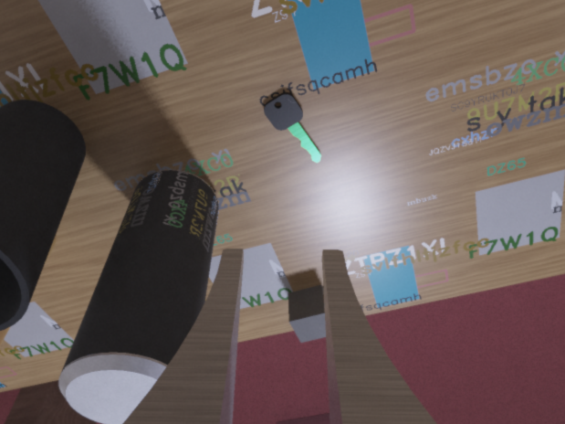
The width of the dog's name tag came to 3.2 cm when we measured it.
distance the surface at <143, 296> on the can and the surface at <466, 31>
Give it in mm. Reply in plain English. It comes to 199 millimetres.
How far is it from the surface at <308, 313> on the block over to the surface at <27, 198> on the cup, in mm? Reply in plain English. About 198 millimetres apart.
